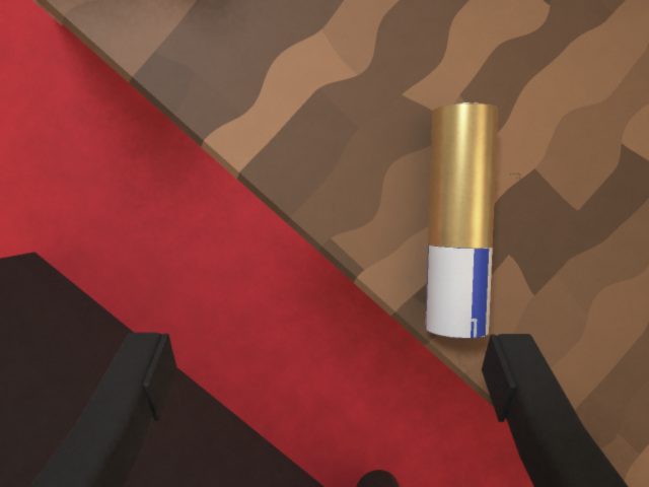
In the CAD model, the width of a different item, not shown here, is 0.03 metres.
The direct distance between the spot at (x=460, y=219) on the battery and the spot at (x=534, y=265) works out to 0.04 metres.
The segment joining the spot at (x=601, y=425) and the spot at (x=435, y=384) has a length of 0.86 metres.
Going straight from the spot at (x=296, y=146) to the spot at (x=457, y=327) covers 0.07 metres.
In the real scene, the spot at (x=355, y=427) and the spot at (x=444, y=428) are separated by 0.18 metres, point to point.
